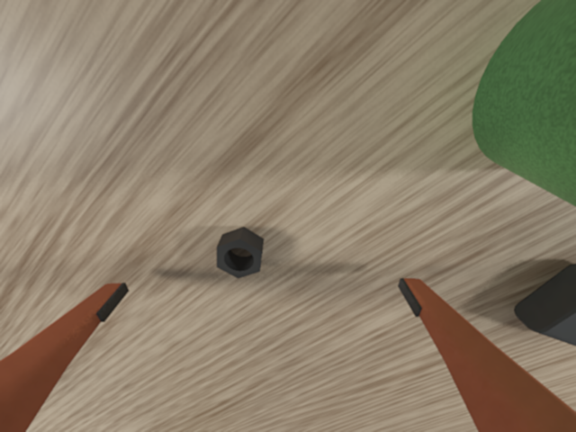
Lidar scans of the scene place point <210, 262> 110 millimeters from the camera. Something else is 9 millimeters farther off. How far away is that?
119 millimeters.
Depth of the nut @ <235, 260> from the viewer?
Roughly 104 millimeters.
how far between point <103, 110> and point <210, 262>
Roughly 72 millimeters.
